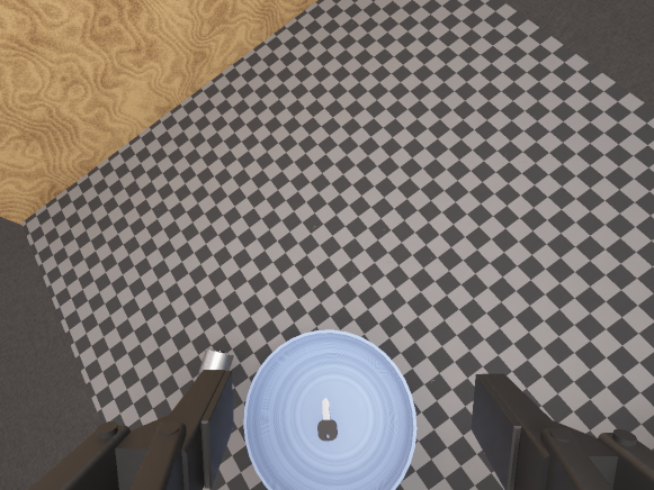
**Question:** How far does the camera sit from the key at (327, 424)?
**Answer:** 437 mm or so.

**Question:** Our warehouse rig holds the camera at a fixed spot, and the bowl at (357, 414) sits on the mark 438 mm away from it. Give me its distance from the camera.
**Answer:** The depth is 438 mm.

